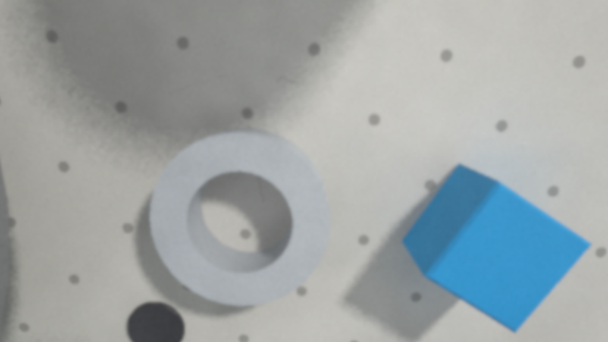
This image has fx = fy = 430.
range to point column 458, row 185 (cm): 13.2
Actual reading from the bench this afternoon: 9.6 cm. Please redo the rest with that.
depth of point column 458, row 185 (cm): 9.6
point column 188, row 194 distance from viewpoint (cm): 9.2
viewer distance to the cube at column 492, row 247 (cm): 8.3
